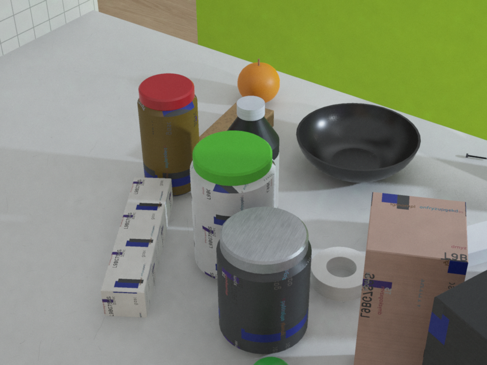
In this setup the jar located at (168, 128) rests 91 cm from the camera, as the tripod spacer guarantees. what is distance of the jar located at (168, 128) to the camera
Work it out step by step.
Distance from the camera ≈ 91.0 cm, as given
No estimate is needed, so the answer is 91.0 cm.
